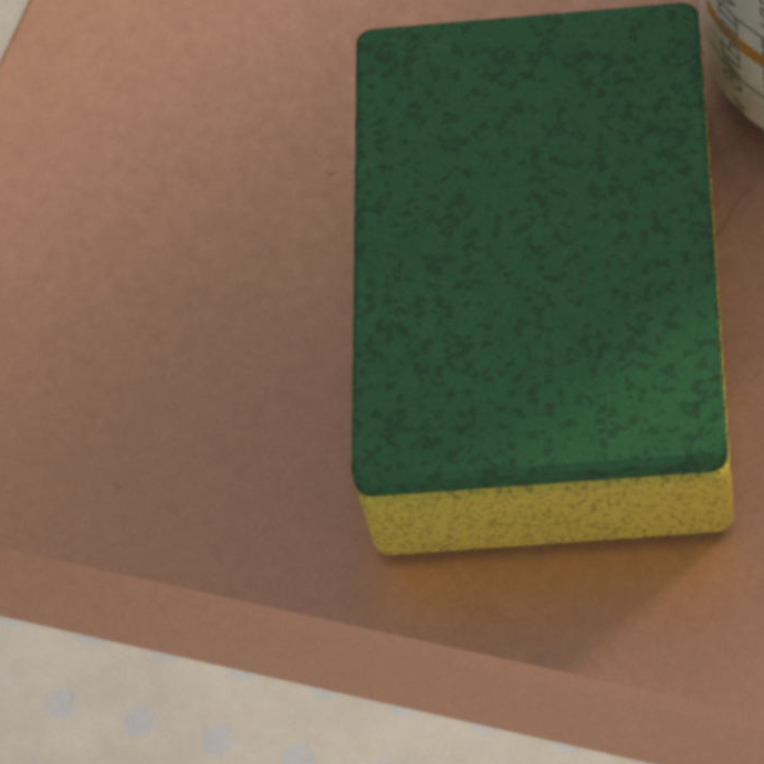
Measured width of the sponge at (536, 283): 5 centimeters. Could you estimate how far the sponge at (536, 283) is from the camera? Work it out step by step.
True span = 5.0 cm (given)
Edges: (354, 290), (717, 266)
Span in the image = √((717 - 354)² + (290 - 266)²) = 364 px
Focal length ≈ 2880 px
Depth = focal length × true span / span in the image = 2880 × 5.0 / 364 = 39.6 cm
